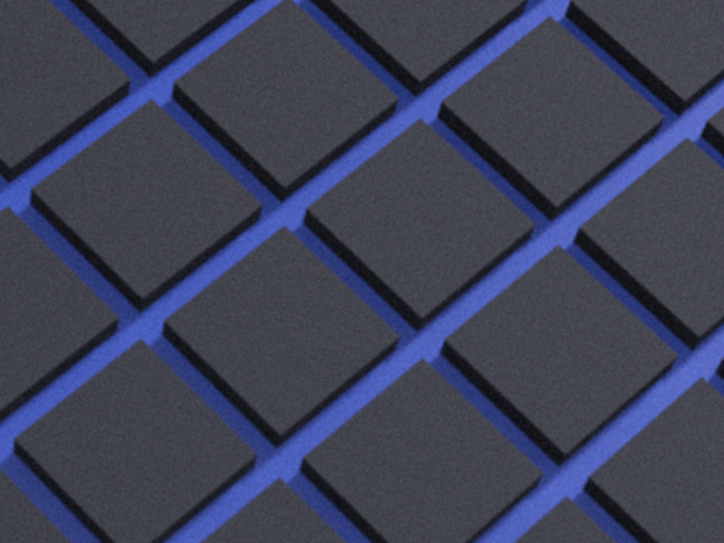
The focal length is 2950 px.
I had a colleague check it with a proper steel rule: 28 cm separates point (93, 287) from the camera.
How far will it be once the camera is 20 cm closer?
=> 8 cm
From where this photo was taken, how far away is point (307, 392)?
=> Around 27.4 cm
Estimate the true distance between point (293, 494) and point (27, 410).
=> Around 2.6 cm
